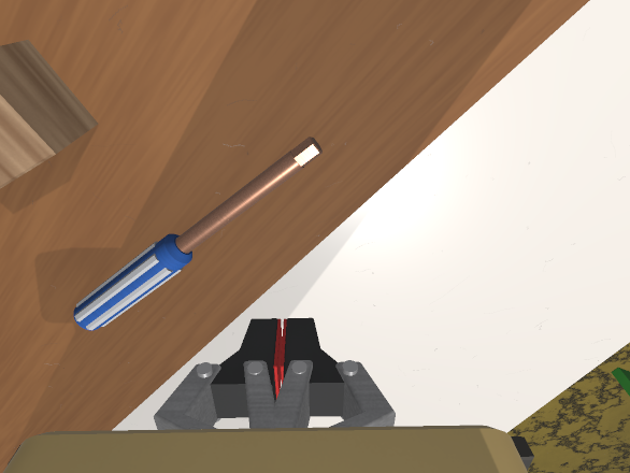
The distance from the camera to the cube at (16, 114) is 125 millimetres.
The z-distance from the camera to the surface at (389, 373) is 254 millimetres.
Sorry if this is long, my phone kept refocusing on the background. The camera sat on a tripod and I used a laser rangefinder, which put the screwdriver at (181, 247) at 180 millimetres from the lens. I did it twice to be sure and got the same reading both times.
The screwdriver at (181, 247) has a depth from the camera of 180 millimetres.
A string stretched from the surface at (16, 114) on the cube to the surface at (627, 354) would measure 1807 millimetres.
